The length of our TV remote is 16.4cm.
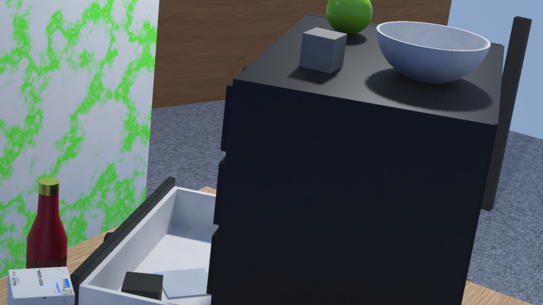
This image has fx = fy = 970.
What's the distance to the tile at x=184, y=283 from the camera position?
about 143.2cm
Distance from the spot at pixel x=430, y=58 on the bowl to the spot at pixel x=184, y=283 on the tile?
about 52.7cm
